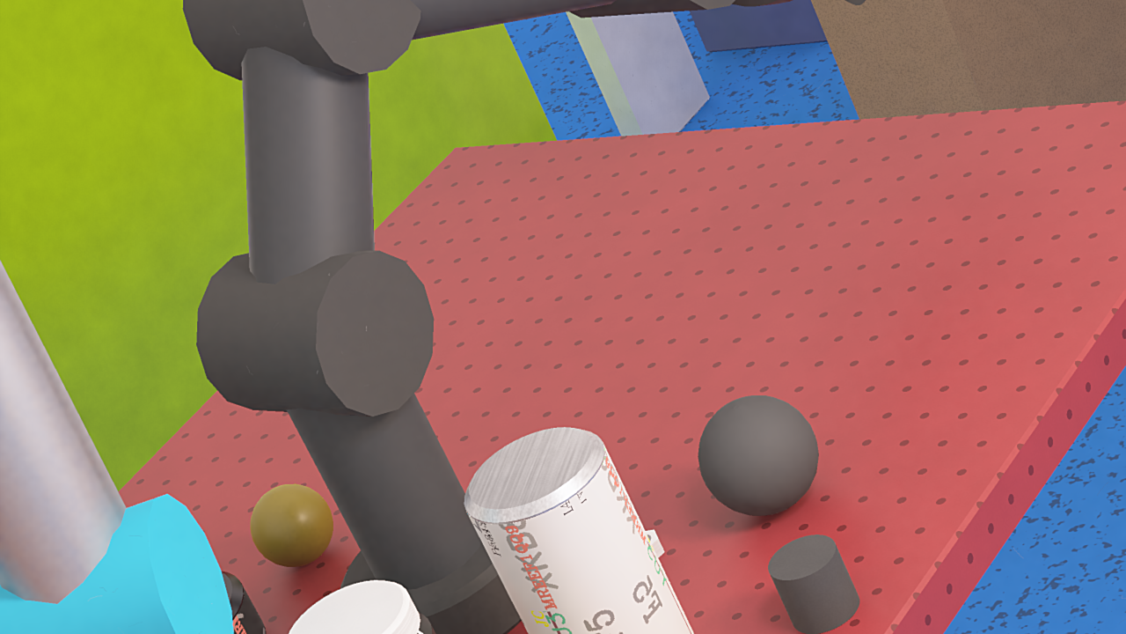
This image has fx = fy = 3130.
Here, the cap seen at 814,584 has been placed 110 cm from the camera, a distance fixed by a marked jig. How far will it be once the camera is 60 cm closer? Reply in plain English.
That comes to 50 cm.
